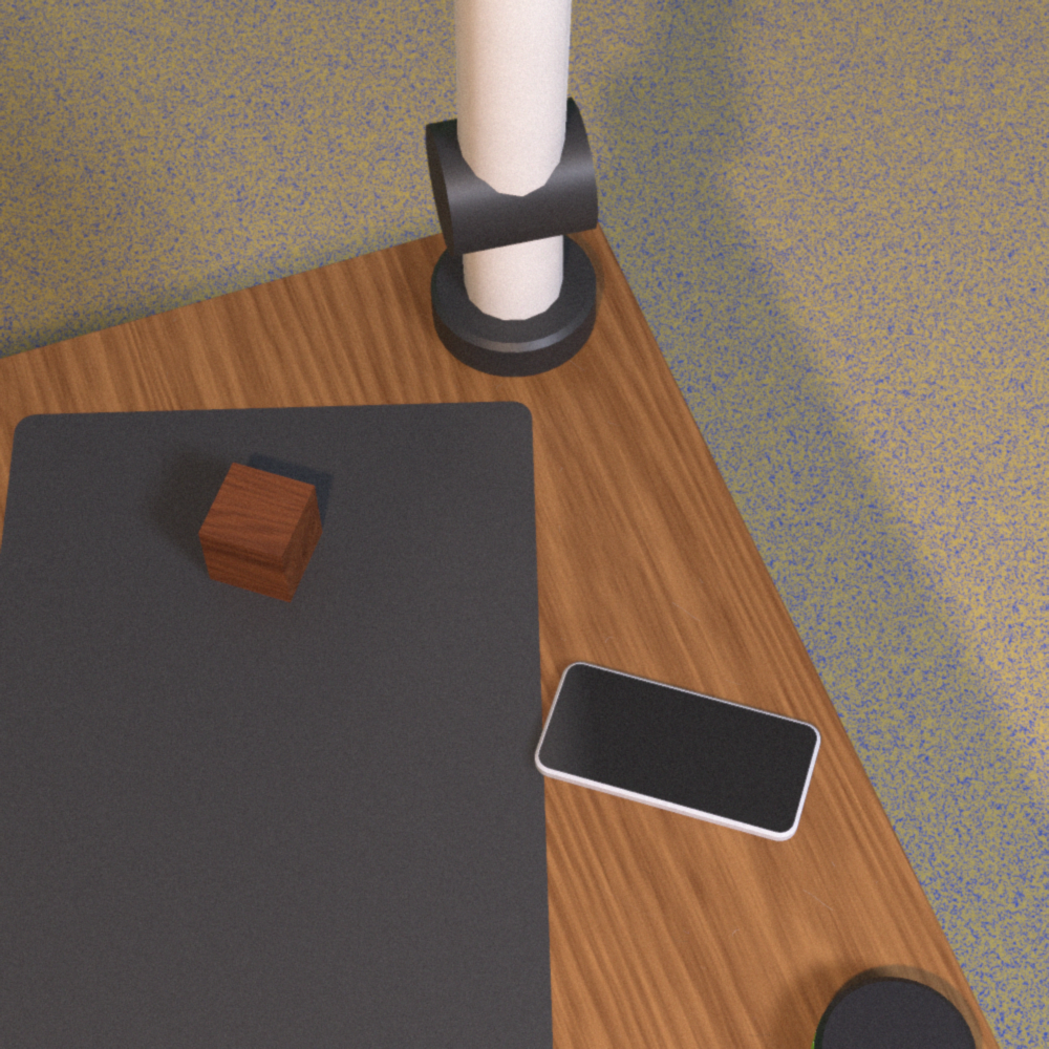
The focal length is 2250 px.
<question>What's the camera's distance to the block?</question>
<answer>1.32 meters</answer>
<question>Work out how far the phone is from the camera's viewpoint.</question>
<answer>1.29 meters</answer>
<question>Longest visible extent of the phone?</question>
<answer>0.15 meters</answer>
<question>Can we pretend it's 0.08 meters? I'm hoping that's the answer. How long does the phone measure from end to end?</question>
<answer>0.15 meters</answer>
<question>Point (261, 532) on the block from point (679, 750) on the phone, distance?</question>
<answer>0.27 meters</answer>
